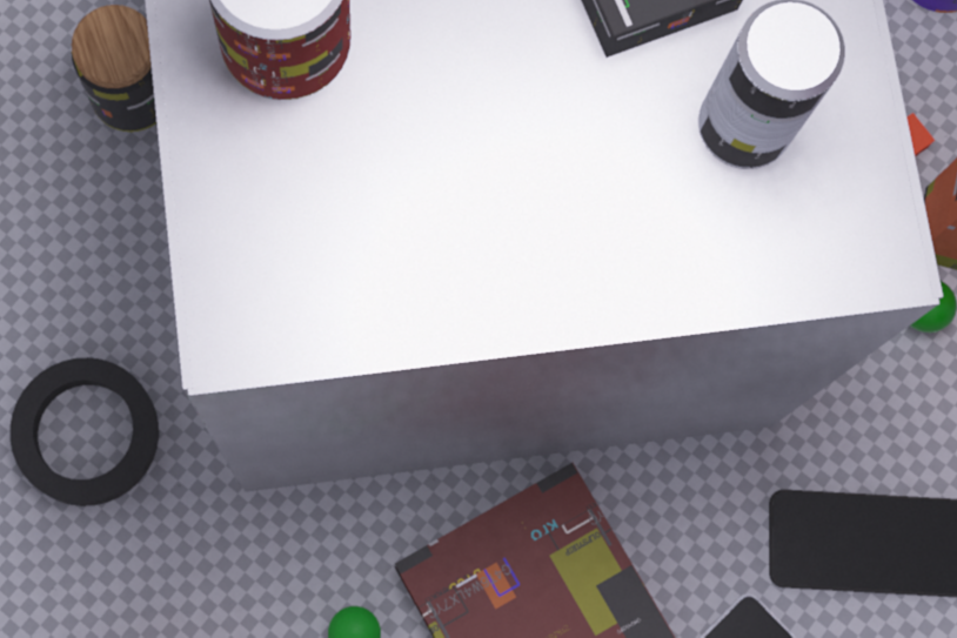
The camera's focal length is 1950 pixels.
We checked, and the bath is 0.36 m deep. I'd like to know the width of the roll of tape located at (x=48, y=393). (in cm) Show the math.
Depth ≈ 148.5 cm
Edges: (32, 484), (136, 379)
Size in pixels = √((136 - 32)² + (484 - 379)²) = 148 px
Physical size = depth × size in pixels / focal length = 148.5 × 148 / 1950 = 11.3 cm
